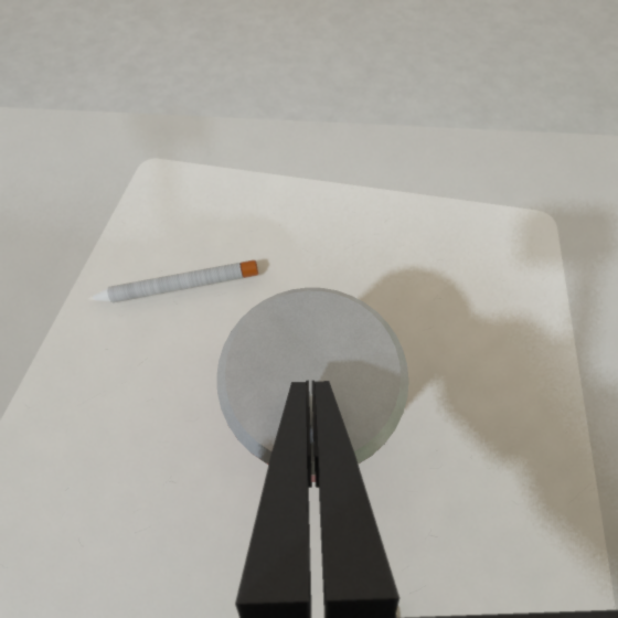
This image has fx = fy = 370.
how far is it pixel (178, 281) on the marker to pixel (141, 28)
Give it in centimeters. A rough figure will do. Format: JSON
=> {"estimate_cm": 215}
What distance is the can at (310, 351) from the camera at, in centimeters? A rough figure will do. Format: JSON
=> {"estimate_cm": 14}
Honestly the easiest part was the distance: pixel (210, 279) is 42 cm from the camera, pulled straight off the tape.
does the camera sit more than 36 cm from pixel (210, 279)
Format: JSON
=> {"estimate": true}
